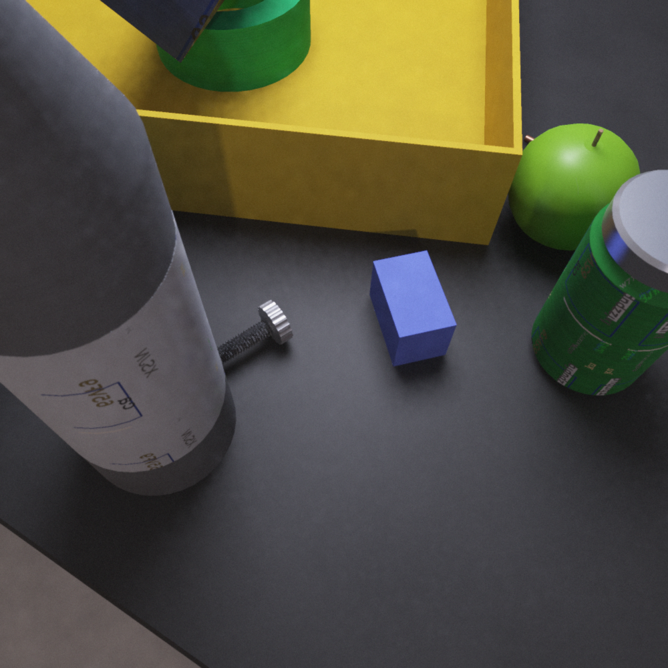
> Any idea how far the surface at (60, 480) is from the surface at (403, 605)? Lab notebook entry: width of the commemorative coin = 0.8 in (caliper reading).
6.9 in
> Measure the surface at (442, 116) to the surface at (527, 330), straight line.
6.7 in
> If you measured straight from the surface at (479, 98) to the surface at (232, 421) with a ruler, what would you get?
11.4 in
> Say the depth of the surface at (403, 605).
11.1 in
